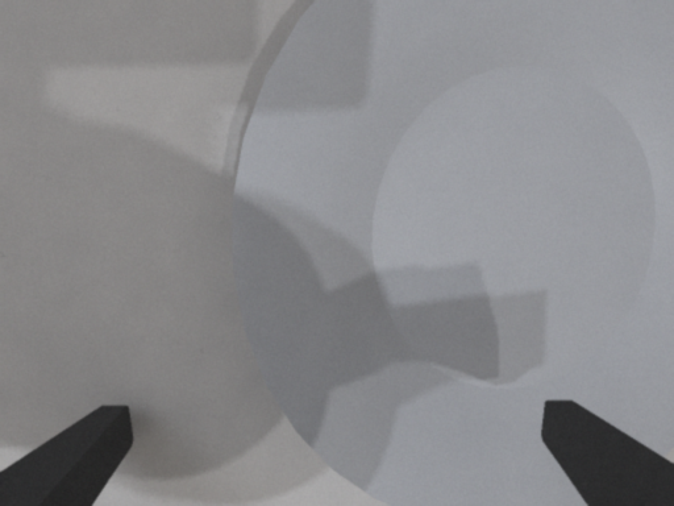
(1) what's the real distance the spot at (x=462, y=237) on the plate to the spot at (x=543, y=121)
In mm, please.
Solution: My estimate is 42 mm.
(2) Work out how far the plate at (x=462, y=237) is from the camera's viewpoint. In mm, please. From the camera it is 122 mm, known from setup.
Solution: The camera is 122 mm from the plate at (x=462, y=237).
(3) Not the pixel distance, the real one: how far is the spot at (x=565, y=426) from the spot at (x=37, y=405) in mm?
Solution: Straight line: 130 mm.
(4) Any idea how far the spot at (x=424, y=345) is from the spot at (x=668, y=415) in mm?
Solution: It comes to 87 mm.
